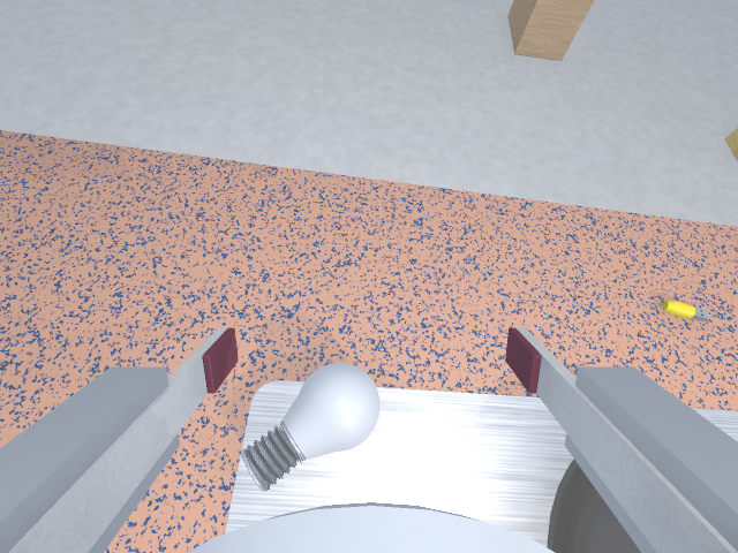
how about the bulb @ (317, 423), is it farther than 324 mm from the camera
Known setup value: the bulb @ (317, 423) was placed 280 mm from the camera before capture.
no

